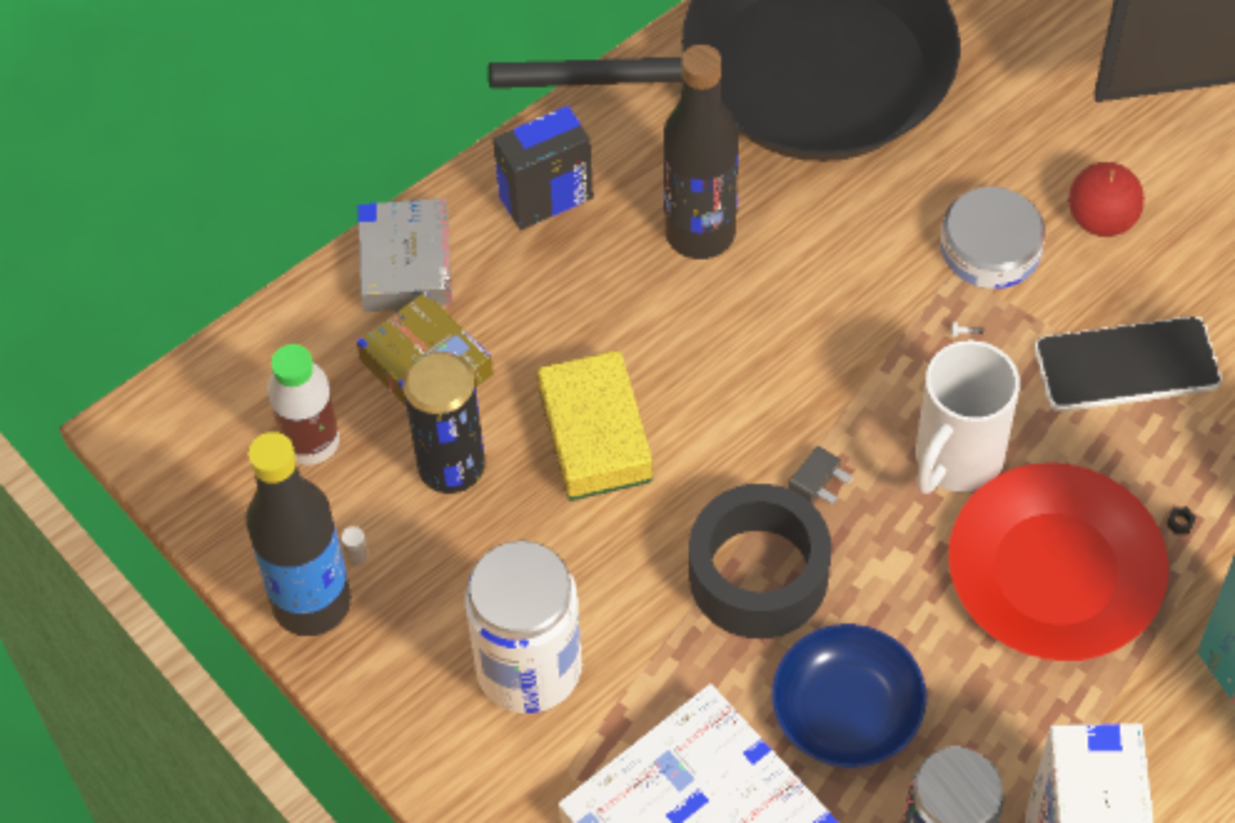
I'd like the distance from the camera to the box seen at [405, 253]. Around 2.11 m.
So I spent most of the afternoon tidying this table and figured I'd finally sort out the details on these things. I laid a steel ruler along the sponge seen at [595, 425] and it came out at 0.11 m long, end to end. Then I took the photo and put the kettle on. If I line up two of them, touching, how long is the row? 0.22 m.
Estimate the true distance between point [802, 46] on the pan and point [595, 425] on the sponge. Around 0.44 m.
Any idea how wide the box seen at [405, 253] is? Around 0.07 m.
